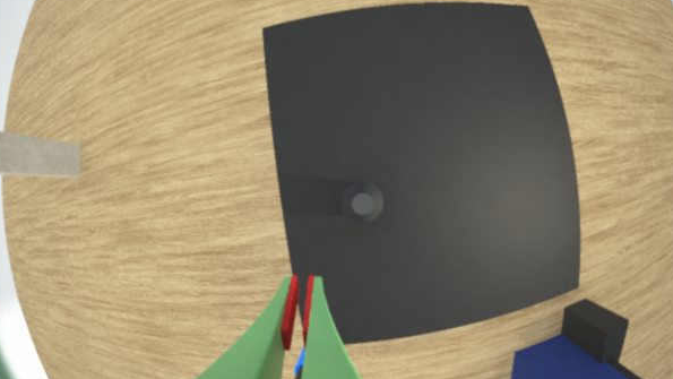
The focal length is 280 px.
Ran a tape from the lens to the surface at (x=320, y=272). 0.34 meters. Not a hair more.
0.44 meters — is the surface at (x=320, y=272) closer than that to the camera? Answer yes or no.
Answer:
Yes.
